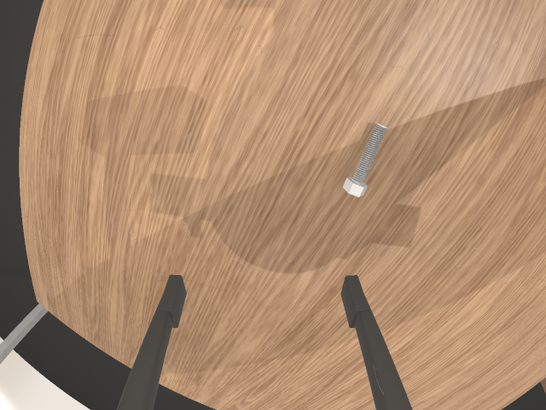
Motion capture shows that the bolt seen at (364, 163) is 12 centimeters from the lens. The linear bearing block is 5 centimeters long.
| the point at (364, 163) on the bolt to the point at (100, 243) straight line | 18 centimeters |
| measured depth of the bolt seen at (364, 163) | 12 centimeters |
